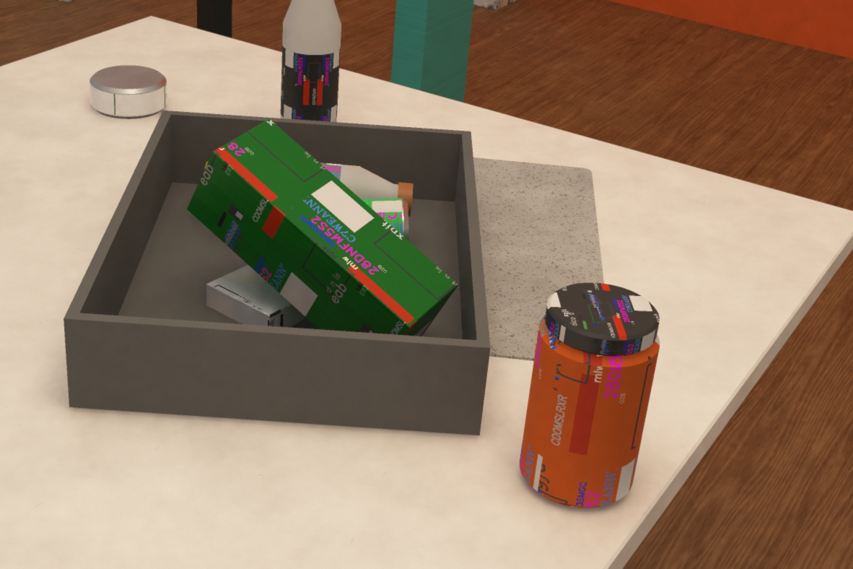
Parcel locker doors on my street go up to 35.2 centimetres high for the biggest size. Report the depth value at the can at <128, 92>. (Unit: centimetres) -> Roughly 141.3 centimetres.
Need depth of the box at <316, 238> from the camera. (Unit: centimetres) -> Roughly 96.3 centimetres.
